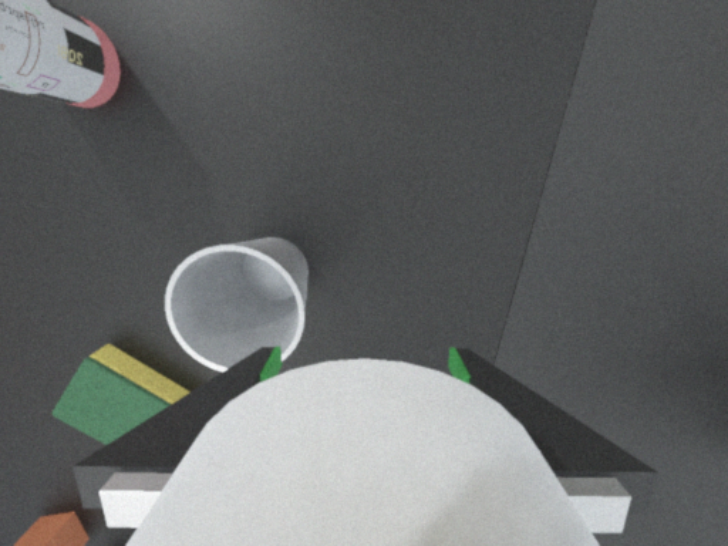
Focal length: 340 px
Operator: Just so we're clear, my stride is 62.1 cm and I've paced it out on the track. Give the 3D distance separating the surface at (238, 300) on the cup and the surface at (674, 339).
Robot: ~144.6 cm
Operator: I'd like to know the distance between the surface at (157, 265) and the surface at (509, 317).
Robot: ~107.1 cm
